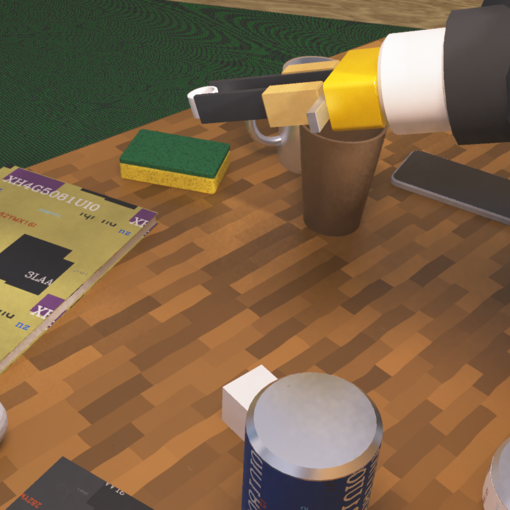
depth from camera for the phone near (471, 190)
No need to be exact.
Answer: 82 cm
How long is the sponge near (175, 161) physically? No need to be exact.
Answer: 10 cm
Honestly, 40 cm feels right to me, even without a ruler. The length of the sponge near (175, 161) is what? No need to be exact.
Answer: 10 cm
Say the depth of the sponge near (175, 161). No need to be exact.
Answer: 77 cm
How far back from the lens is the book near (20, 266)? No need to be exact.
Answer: 65 cm
